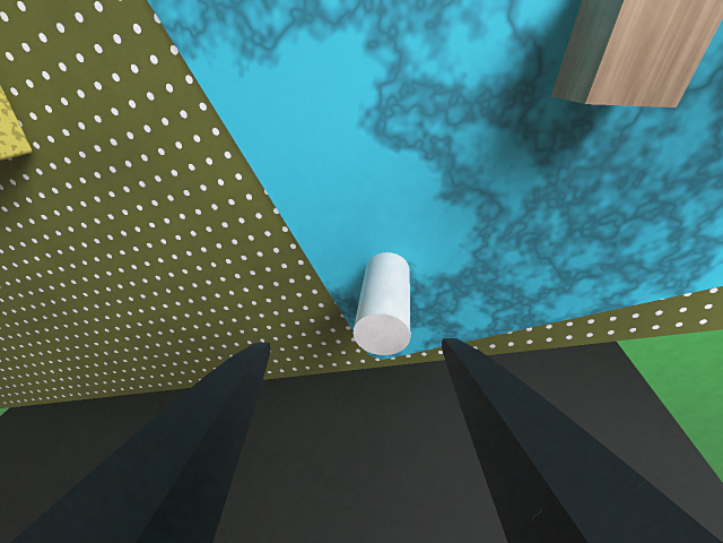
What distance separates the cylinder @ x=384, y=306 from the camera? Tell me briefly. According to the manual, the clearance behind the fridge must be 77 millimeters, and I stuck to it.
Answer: Around 153 millimeters.
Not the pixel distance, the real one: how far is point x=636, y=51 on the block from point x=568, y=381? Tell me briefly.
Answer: Roughly 569 millimeters in a straight line.
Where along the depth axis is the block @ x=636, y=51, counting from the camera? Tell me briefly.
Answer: The block @ x=636, y=51 sits about 105 millimeters away.
